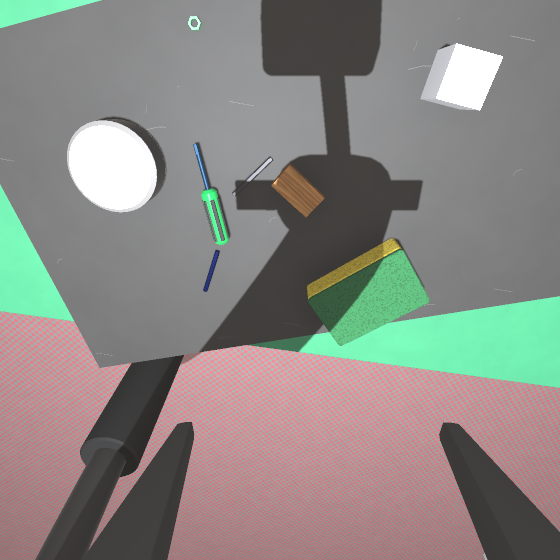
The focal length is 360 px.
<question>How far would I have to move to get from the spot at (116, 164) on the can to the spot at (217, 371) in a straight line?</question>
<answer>The direct distance between the spot at (116, 164) on the can and the spot at (217, 371) works out to 118.3 cm.</answer>
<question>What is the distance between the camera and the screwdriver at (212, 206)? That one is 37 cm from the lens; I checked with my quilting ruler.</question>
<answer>Along the camera's viewing axis, the screwdriver at (212, 206) is 37 cm out.</answer>
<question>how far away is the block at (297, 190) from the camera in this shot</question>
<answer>Along the camera's viewing axis, the block at (297, 190) is 36.3 cm out.</answer>
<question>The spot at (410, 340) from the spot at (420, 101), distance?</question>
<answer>Straight-line distance, the spot at (410, 340) to the spot at (420, 101): 27.8 cm.</answer>
